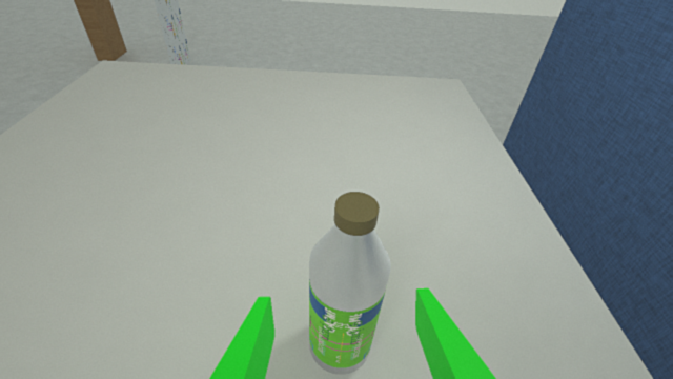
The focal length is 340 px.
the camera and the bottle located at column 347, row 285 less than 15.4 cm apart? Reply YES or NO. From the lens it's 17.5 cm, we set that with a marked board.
NO.
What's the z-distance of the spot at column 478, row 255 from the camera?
The camera is 32.8 cm from the spot at column 478, row 255.
